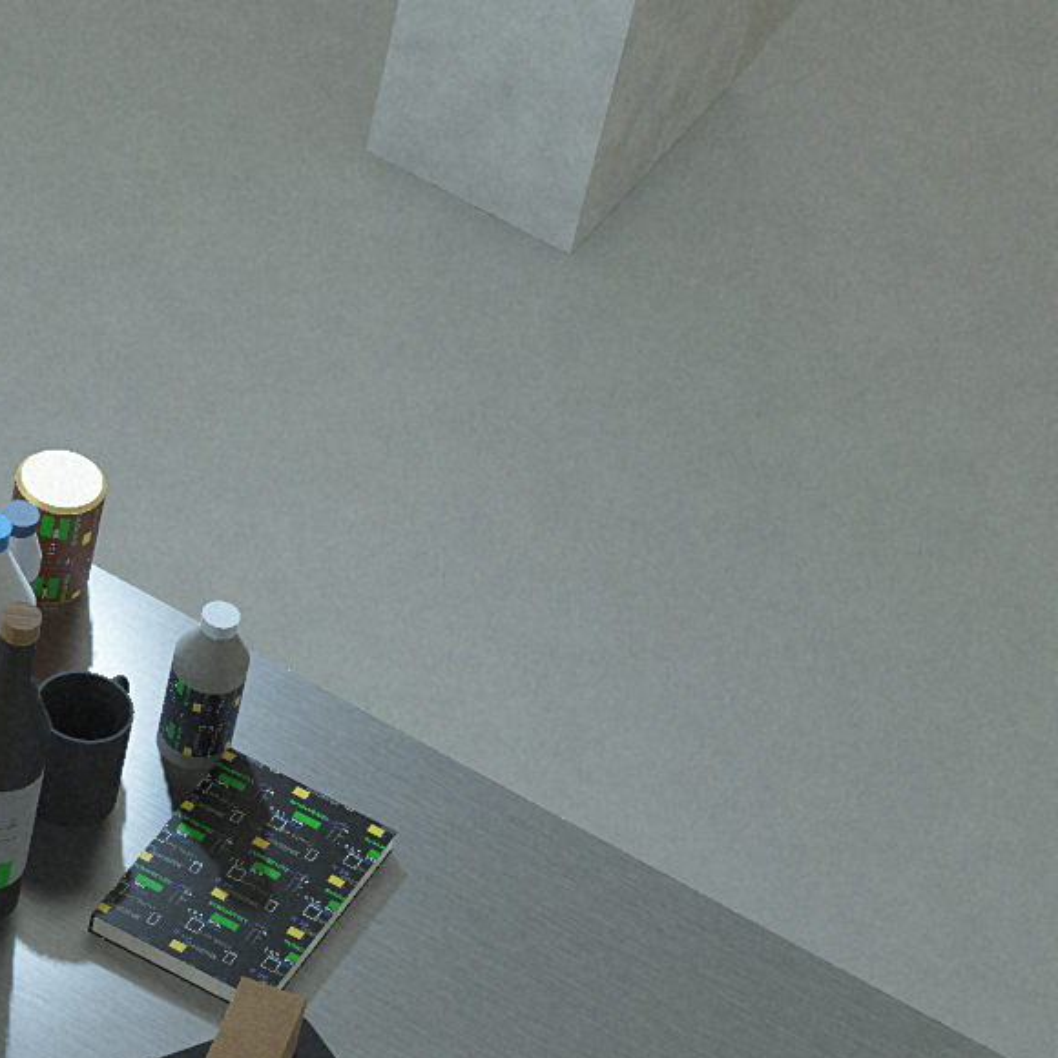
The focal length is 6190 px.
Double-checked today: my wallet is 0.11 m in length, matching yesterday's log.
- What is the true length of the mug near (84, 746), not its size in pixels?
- 0.12 m
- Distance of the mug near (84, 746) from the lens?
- 4.81 m
